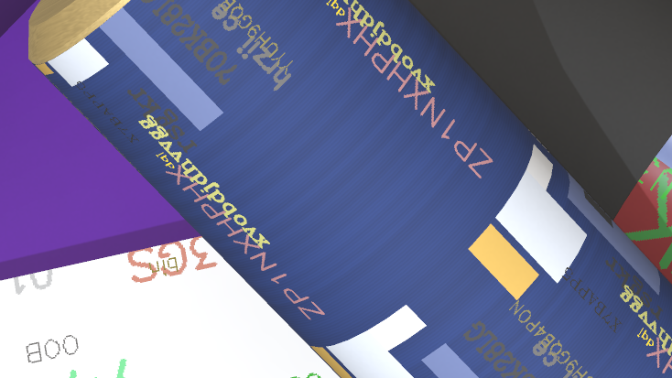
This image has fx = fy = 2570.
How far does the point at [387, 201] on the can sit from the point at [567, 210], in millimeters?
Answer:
34
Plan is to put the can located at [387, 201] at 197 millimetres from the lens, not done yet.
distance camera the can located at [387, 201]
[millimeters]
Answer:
416
